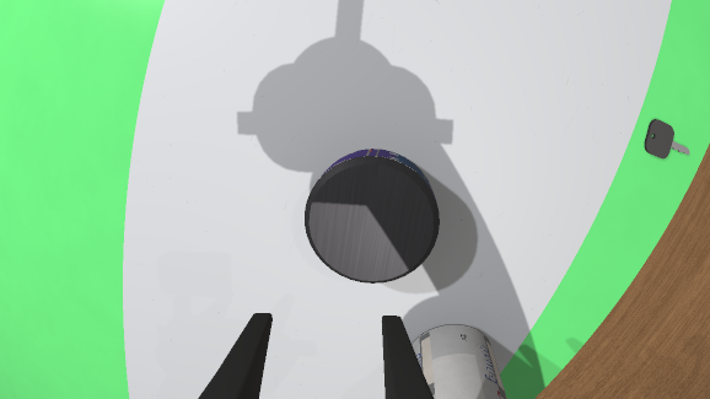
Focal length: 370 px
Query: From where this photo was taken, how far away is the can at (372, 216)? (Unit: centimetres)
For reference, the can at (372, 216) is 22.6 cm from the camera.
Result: 22.6 cm.
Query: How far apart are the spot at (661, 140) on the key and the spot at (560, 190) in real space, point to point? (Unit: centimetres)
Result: About 9.8 cm.
